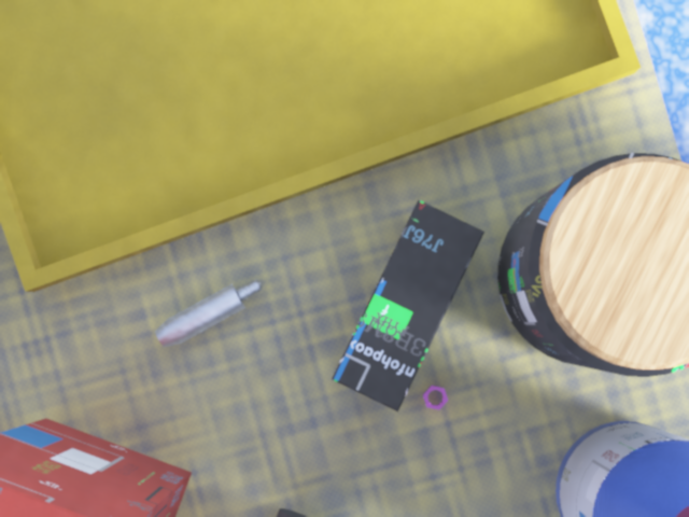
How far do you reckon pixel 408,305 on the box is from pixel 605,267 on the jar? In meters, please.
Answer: 0.102 meters
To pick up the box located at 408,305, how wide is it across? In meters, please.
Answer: 0.028 meters
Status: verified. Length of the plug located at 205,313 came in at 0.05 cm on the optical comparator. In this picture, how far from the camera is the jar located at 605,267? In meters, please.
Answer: 0.549 meters
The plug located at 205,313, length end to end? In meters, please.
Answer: I think there's been a mix-up: it looks like 0.05 meters, not 0.05 cm.
